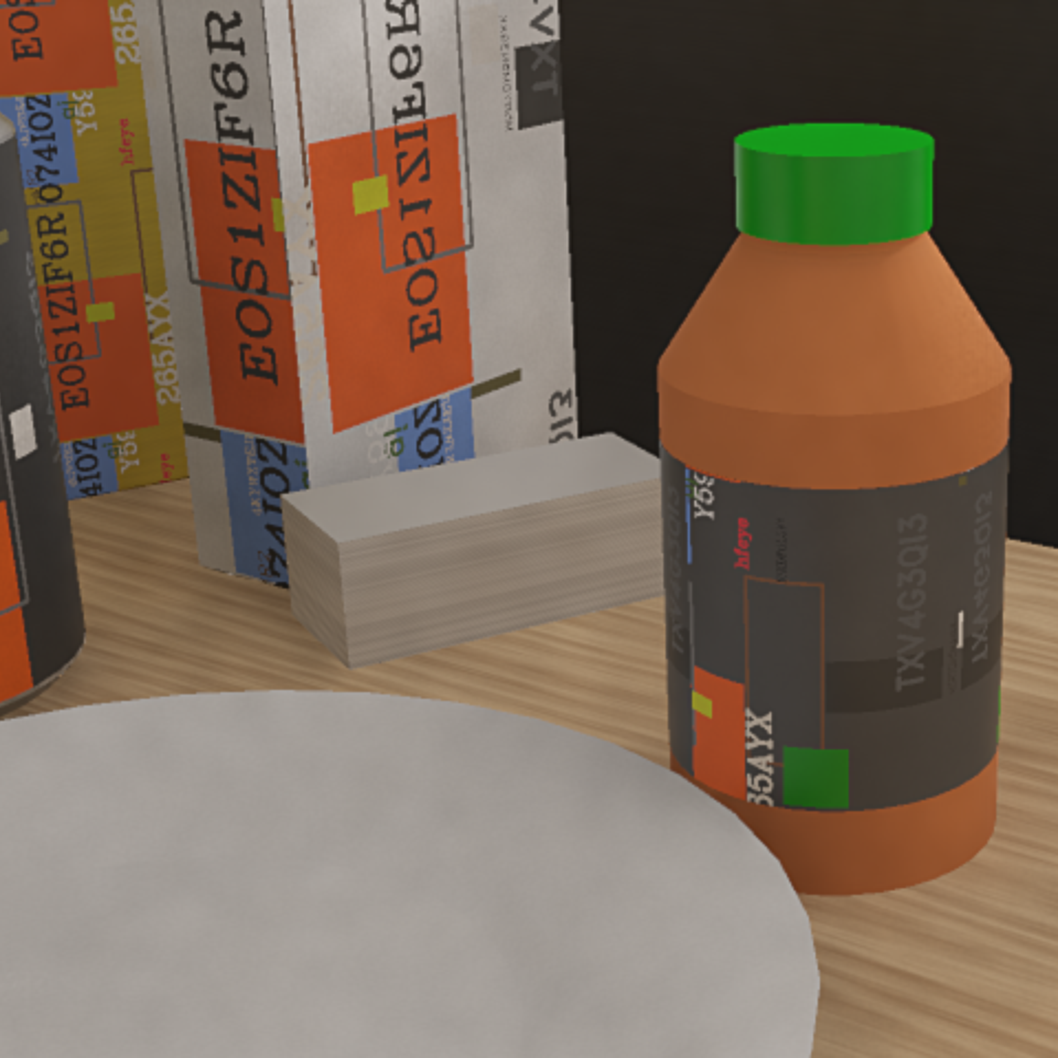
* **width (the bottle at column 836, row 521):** 5.3 cm
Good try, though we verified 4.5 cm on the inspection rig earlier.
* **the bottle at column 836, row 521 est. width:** 4.5 cm
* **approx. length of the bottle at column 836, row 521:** 10.1 cm
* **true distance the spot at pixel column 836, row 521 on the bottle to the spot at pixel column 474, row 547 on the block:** 11.1 cm
